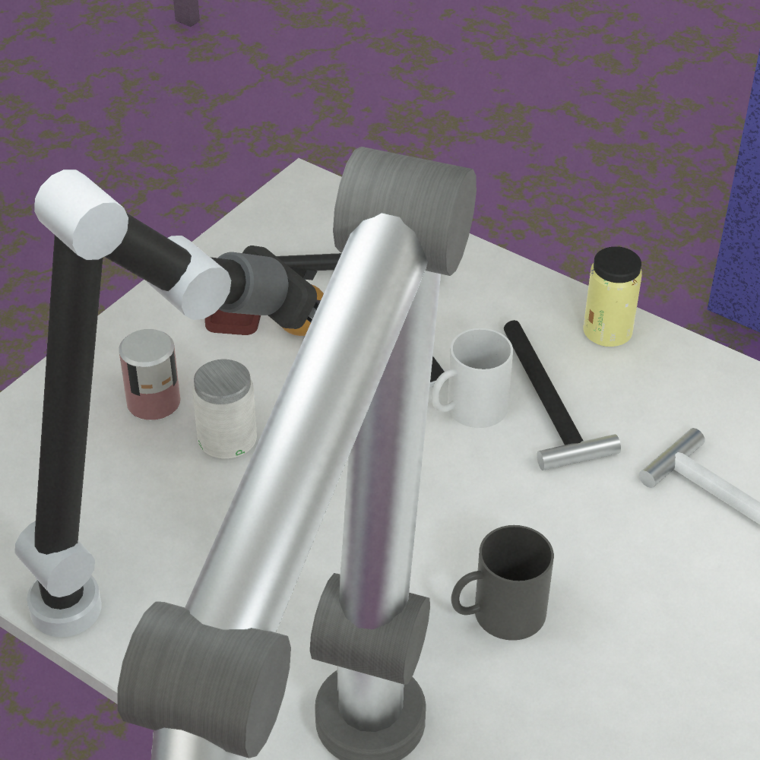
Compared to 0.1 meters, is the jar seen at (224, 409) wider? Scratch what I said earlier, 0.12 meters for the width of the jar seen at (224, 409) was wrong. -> no
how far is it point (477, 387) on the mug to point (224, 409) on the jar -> 0.34 meters
